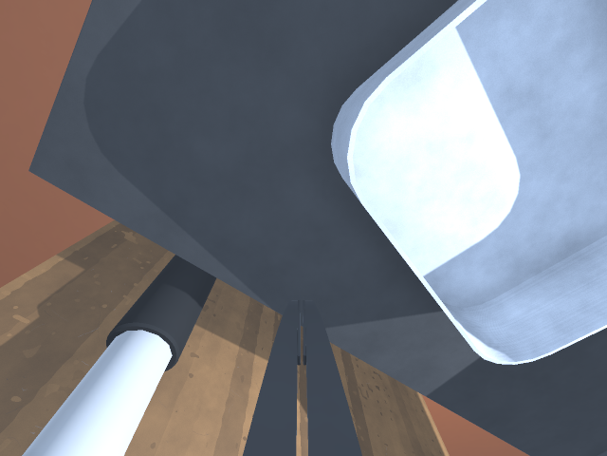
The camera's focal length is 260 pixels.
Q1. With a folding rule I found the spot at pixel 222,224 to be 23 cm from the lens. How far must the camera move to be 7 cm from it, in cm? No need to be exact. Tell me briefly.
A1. That comes to 16 cm.

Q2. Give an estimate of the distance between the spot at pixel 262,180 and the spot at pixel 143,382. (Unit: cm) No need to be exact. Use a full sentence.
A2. The spot at pixel 262,180 and the spot at pixel 143,382 are 20 cm apart.

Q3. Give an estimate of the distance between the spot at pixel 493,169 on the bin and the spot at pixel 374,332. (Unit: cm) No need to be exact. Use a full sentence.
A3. Going straight from the spot at pixel 493,169 on the bin to the spot at pixel 374,332 covers 19 cm.

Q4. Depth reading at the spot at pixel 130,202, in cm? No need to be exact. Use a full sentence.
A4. Measured from the camera, the spot at pixel 130,202 is 22 cm away.

